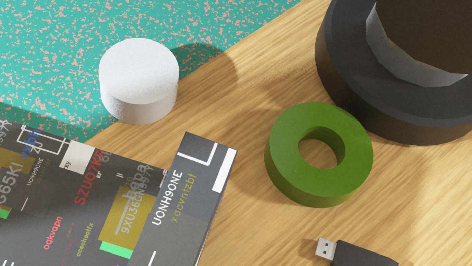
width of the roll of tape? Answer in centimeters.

6.9 cm

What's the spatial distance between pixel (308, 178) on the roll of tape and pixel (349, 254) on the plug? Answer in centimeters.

5.4 cm

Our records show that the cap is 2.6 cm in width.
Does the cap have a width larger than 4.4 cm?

no

